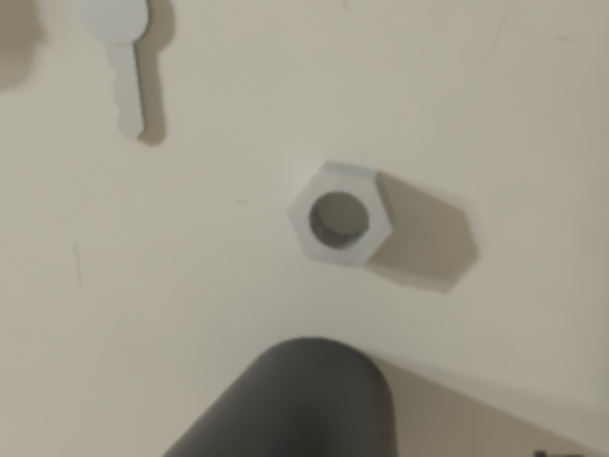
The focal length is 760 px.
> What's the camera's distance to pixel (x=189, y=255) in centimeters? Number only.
23.6
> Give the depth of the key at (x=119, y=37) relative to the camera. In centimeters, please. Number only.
21.7
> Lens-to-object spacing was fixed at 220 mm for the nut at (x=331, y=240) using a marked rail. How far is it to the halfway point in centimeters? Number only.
11
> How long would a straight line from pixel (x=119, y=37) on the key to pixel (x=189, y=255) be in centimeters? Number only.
6.4
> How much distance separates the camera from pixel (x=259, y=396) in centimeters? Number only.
19.3
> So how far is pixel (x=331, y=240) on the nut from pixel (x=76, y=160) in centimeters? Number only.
7.7
